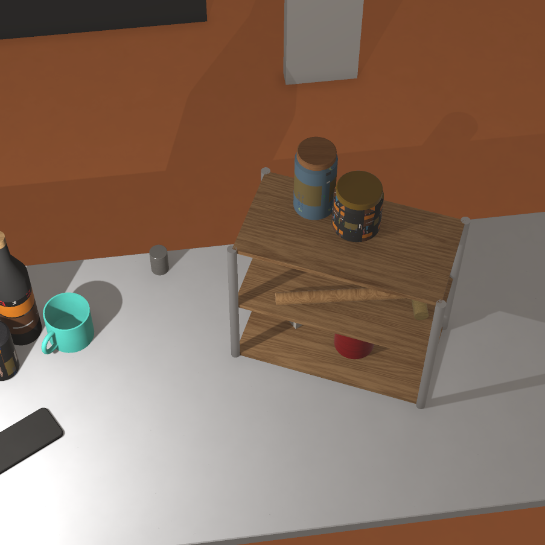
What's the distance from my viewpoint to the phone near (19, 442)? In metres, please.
2.29 metres.

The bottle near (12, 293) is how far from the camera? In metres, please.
I'd say 2.28 metres.

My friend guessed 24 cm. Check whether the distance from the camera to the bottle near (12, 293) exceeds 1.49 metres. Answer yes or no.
Yes

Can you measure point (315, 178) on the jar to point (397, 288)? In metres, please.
I get 0.24 metres.

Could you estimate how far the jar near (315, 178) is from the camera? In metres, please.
Maybe 2.08 metres.

